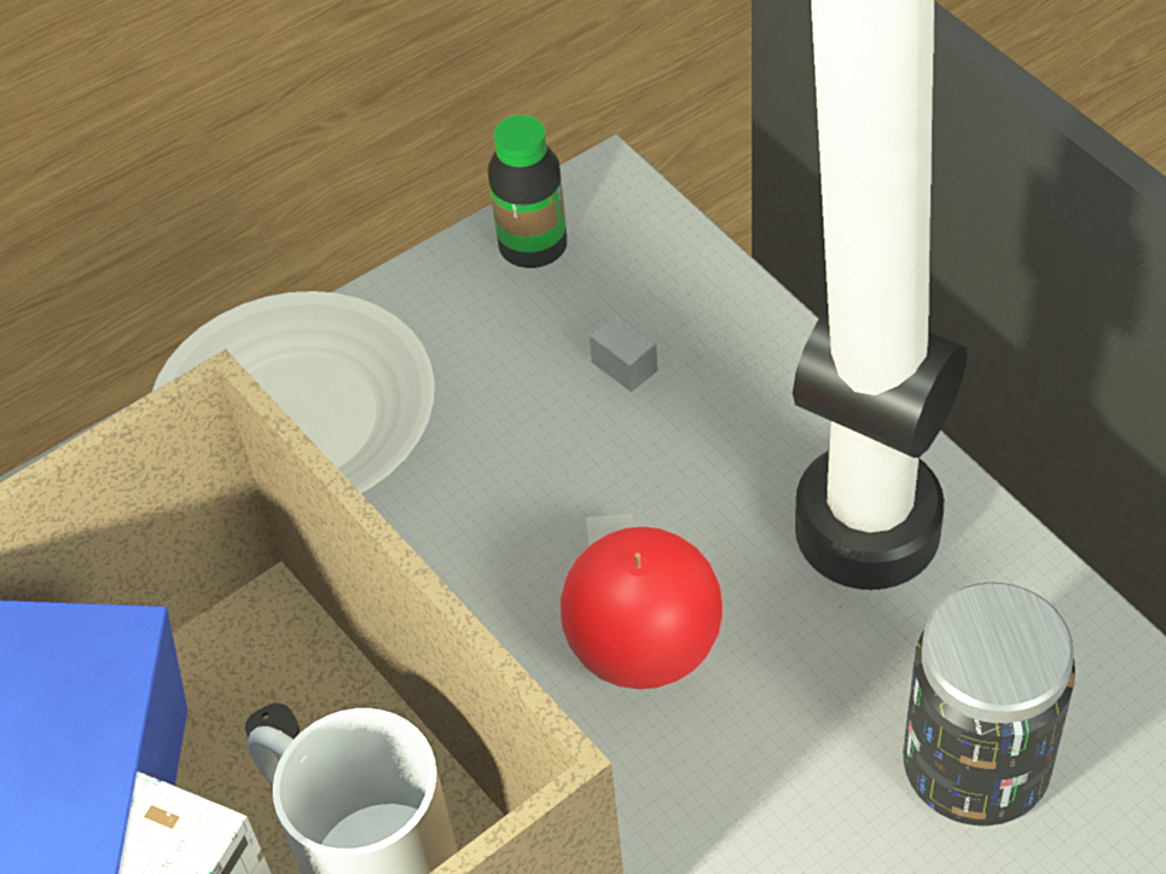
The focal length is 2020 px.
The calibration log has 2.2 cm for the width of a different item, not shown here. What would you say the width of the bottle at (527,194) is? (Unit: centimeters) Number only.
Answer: 4.2
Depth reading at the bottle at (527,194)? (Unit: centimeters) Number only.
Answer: 119.7
